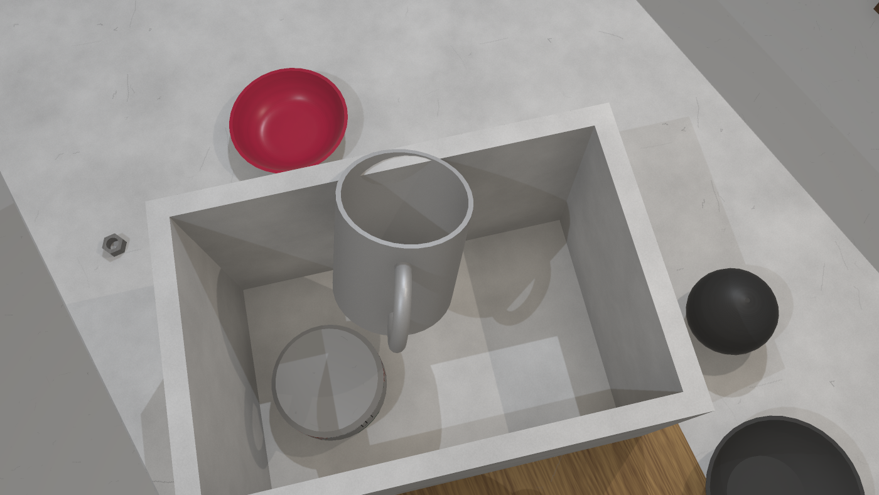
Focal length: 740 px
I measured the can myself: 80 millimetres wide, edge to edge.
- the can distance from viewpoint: 526 millimetres
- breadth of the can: 80 millimetres
